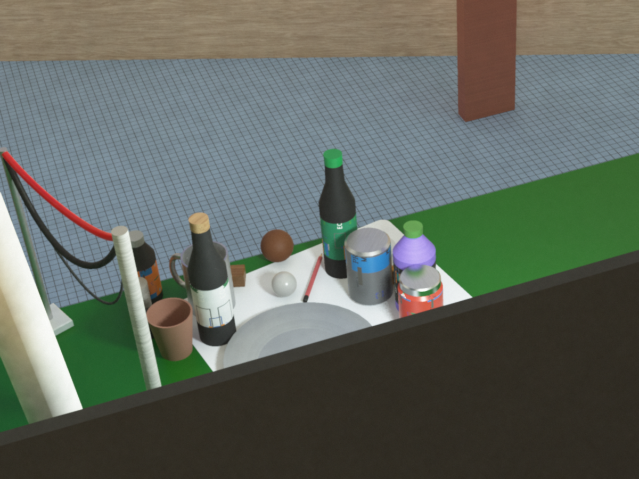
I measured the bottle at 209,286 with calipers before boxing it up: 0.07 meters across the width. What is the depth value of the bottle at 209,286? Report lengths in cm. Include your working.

Real span: about 7.0 cm (as stated)
Edges: (189, 282), (227, 276)
Apparent span = sqrt((227 - 189)^2 + (282 - 276)^2) = 38 px
Focal length: about 1250 px
Distance = focal length * real span / apparent span = 1250 * 7.0 / 38 = 230.3 cm
